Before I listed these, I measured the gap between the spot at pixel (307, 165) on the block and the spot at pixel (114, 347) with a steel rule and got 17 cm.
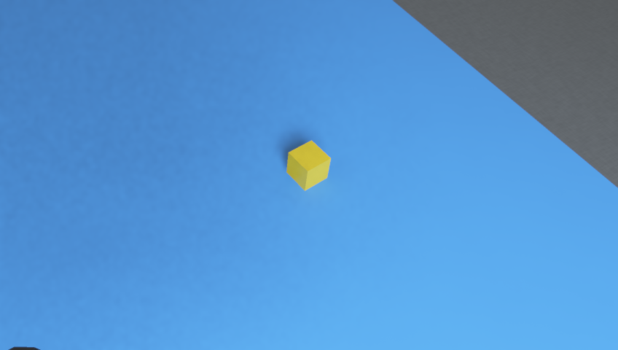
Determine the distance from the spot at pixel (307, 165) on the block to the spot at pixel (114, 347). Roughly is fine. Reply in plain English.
I get 17 cm.

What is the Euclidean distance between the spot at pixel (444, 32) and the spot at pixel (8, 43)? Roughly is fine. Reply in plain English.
I get 154 cm.

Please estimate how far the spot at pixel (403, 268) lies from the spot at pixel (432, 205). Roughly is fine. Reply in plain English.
I get 6 cm.

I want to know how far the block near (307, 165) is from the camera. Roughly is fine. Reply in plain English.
36 cm.

